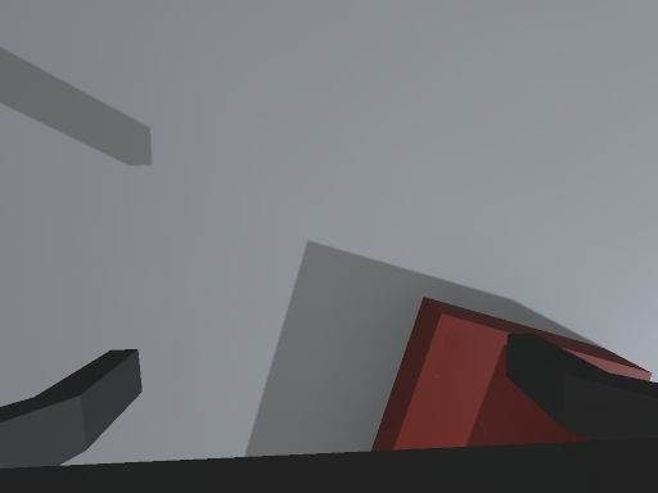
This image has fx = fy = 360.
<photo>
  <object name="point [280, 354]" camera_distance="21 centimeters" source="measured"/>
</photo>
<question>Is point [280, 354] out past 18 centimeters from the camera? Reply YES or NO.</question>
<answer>YES</answer>
